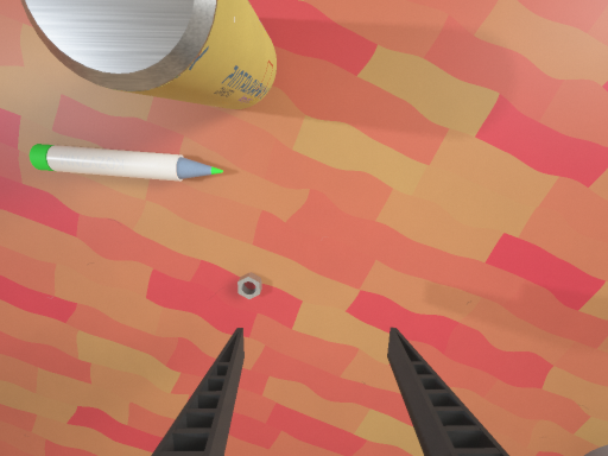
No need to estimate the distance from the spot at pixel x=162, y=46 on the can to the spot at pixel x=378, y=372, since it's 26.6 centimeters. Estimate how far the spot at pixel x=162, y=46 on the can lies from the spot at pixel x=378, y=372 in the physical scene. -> 26.6 centimeters
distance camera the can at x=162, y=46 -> ~8.7 centimeters
